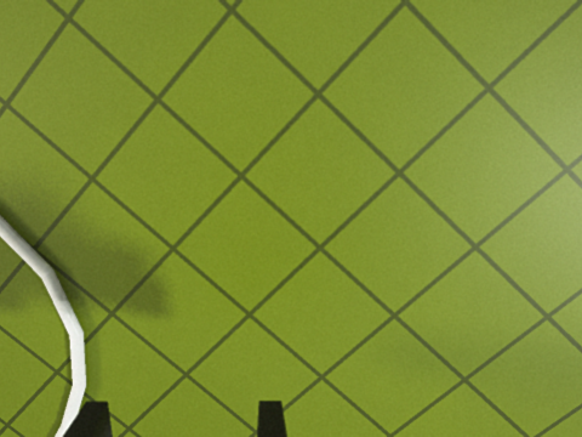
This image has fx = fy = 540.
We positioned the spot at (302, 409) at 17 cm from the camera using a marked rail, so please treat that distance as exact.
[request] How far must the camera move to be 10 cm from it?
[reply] 7 cm.
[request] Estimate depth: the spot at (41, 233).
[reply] Roughly 15.6 cm.
